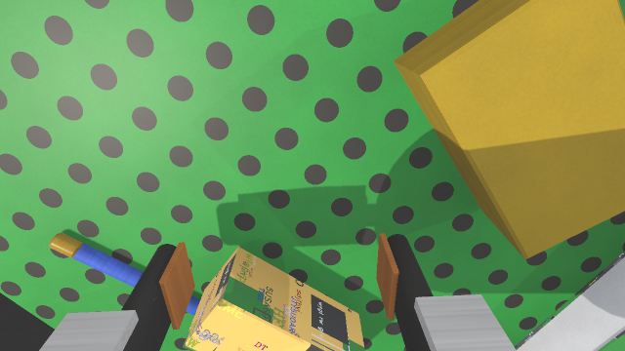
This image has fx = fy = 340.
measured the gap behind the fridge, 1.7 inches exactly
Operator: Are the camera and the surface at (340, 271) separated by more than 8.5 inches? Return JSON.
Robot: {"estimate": false}
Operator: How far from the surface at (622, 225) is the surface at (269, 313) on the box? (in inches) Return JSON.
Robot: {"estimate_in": 6.4}
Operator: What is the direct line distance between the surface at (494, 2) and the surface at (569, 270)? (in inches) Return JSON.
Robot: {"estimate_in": 5.4}
